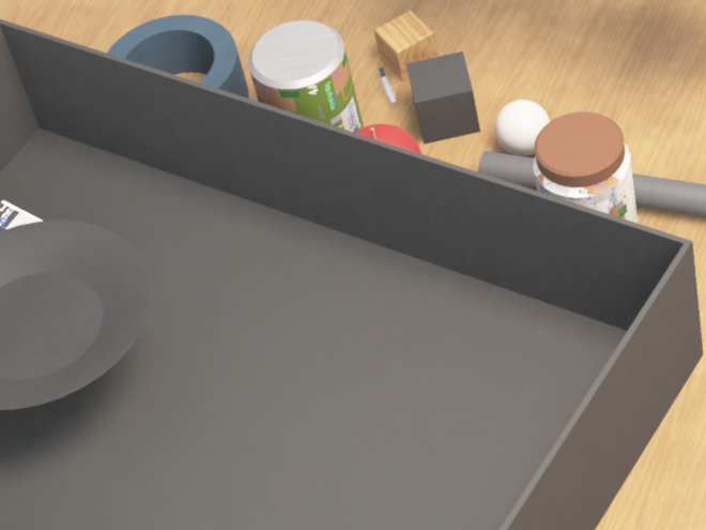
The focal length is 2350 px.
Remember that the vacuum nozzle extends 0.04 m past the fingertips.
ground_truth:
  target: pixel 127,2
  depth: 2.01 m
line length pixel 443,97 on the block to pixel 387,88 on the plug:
0.08 m
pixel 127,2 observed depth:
2.01 m
